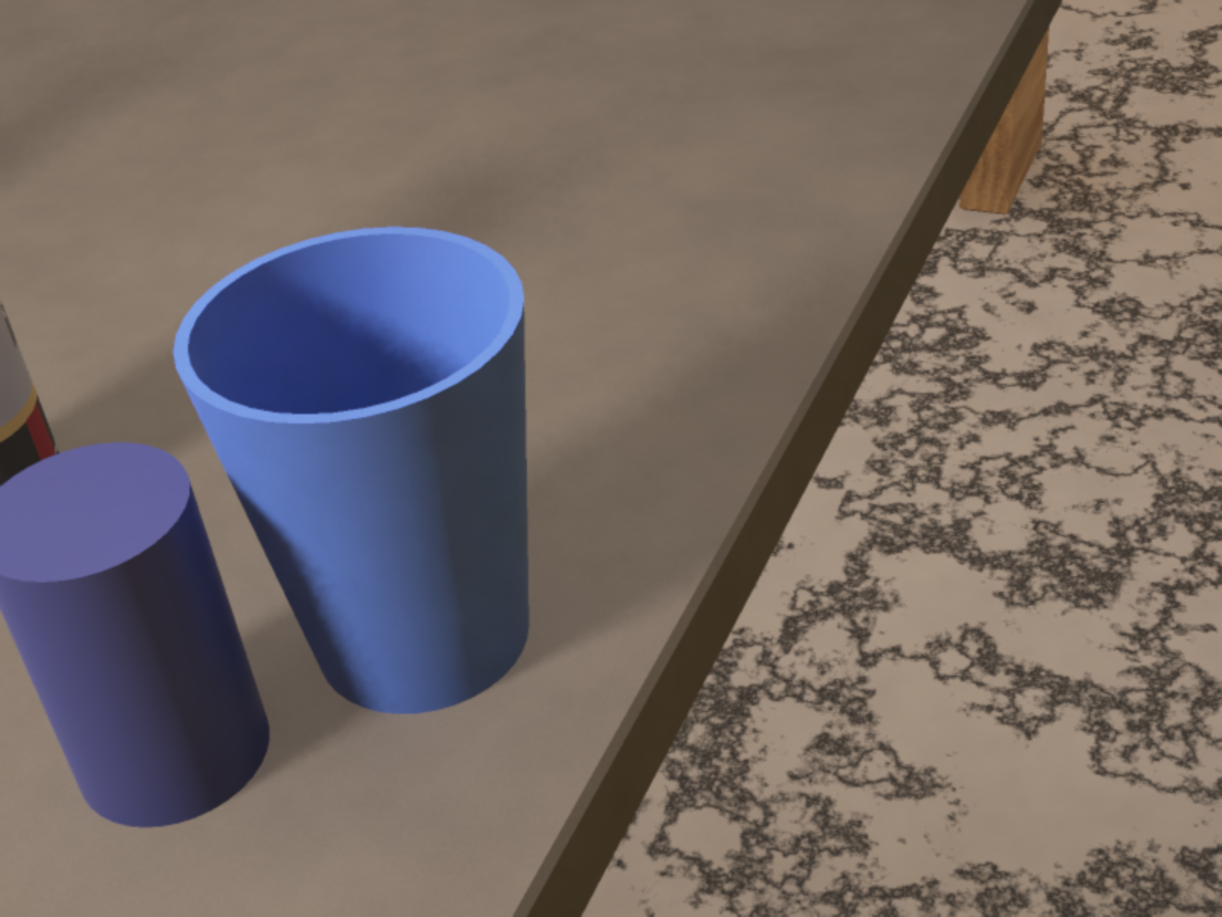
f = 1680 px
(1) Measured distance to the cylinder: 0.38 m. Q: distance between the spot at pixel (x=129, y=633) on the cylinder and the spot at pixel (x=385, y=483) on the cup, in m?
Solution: 0.067 m
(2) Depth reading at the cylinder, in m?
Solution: 0.38 m
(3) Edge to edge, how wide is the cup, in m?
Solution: 0.073 m
